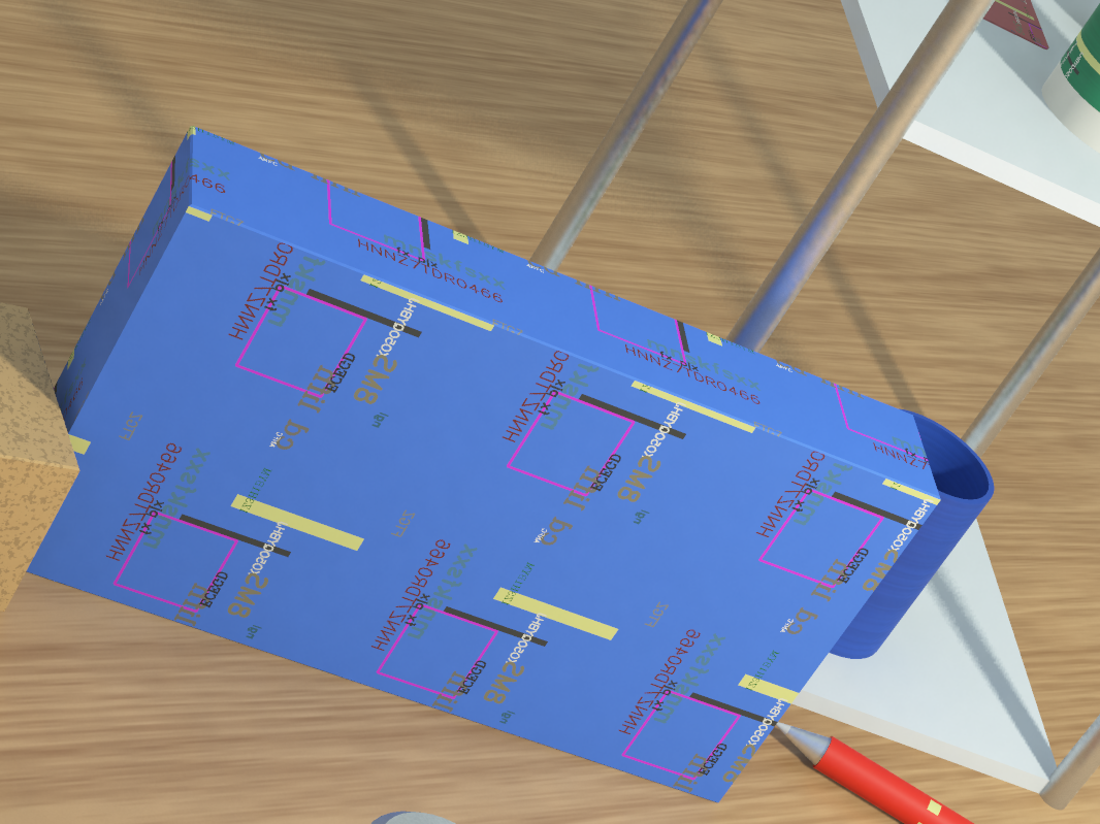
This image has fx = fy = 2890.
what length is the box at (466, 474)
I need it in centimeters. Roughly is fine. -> 34 centimeters
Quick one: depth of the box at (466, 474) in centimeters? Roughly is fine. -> 114 centimeters
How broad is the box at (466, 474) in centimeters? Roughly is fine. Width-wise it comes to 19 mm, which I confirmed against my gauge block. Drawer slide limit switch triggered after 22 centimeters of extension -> 19 mm can't be right. It looks like about 19 centimeters.
